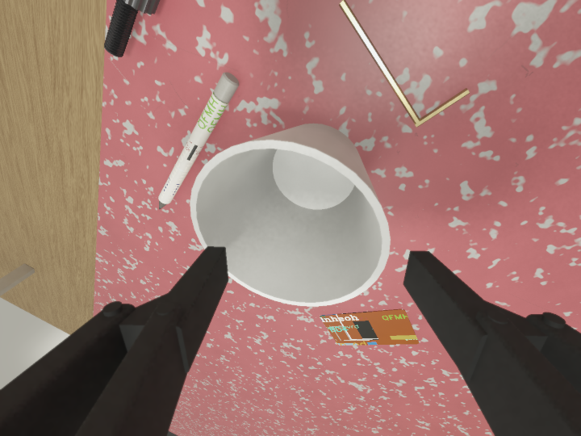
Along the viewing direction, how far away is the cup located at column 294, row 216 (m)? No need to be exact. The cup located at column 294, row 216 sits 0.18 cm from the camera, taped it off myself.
That 0.18 cm doesn't fit this picture. I'd estimate 0.18 meters.
